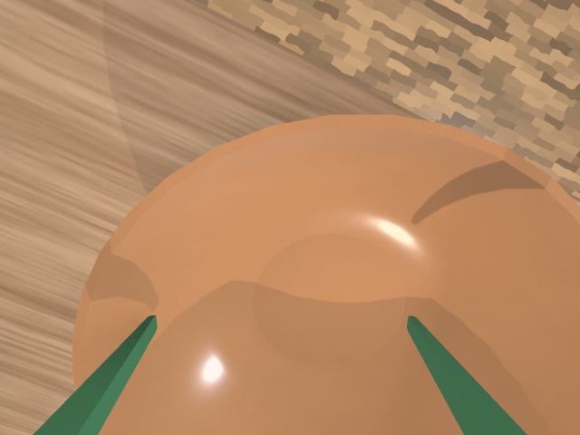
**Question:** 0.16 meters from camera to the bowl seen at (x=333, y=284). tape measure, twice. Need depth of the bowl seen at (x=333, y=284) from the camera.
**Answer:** 0.16 meters from the camera.

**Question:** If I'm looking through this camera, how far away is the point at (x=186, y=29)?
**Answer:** 0.134 meters.

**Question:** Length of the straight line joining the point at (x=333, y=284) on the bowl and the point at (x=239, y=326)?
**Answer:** Straight line: 0.049 meters.

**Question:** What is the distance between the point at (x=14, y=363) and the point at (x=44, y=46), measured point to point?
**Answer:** 0.155 meters

